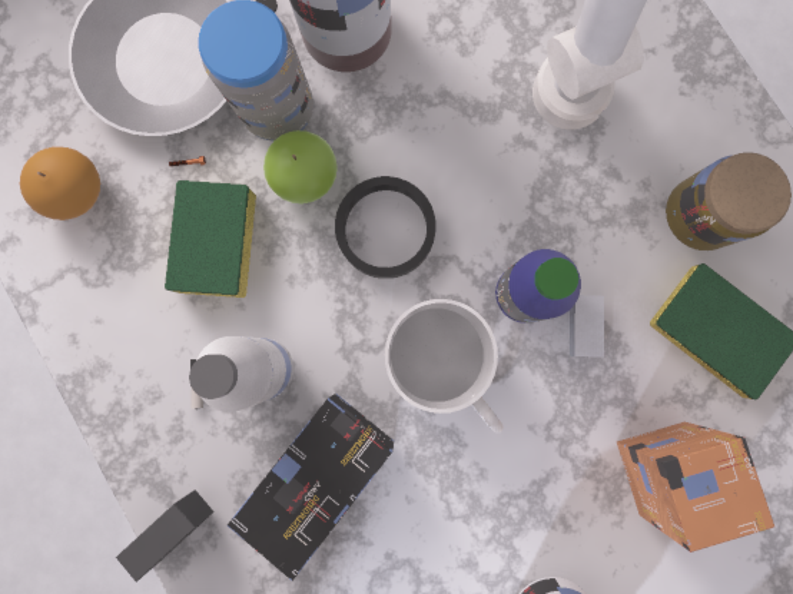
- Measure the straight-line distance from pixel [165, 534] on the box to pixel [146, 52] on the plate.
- Approx. 0.441 m
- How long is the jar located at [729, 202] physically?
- Approx. 0.108 m
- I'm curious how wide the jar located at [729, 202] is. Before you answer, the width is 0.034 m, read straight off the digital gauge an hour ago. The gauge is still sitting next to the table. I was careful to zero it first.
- 0.034 m
